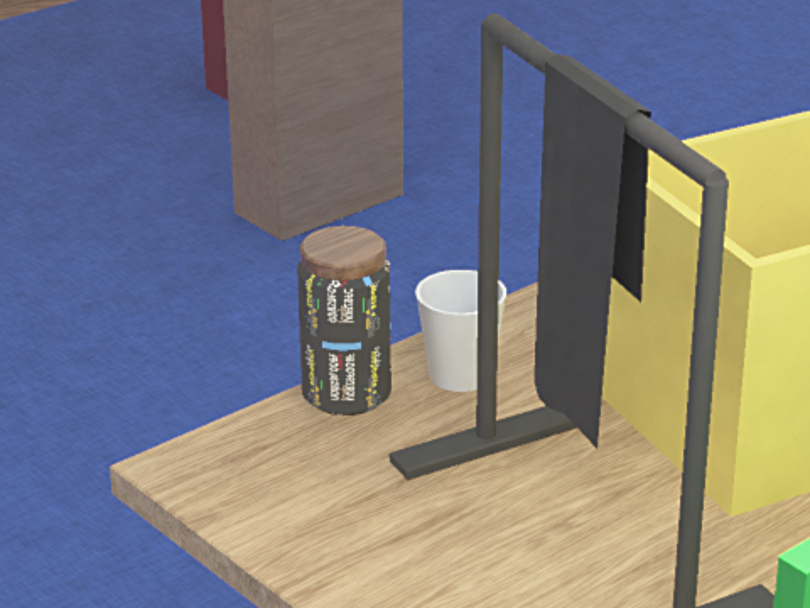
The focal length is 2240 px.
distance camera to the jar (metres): 1.79
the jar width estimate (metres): 0.07
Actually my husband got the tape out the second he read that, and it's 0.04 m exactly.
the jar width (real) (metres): 0.04
